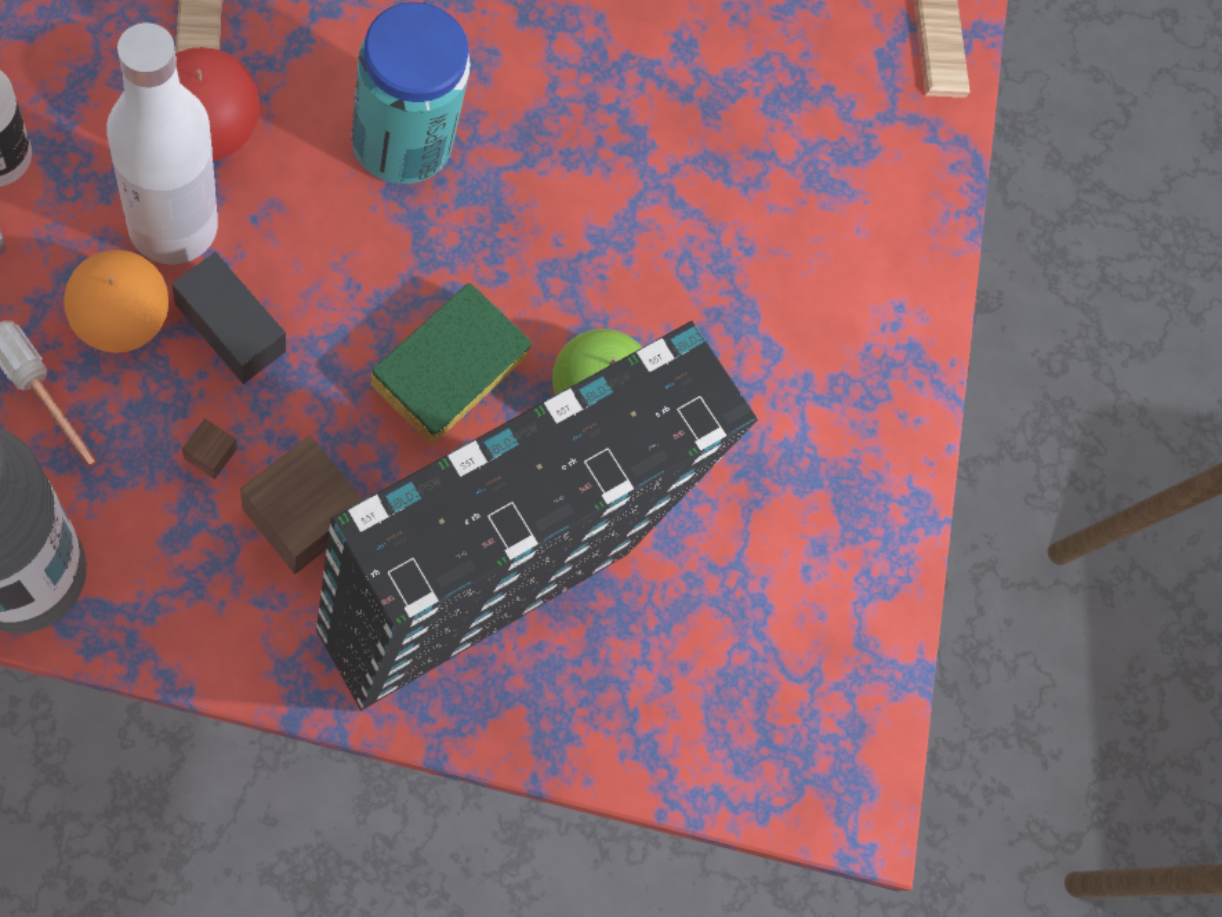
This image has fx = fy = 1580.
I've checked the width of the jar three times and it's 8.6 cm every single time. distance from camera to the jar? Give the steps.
Actual size = 8.6 cm (given)
Opposite edges: (356, 87), (462, 98)
Apparent size = √((462 - 356)² + (98 - 87)²) = 107 px
Distance from the camera = focal length × actual size / apparent size = 1580 × 8.6 / 107 = 127.0 cm
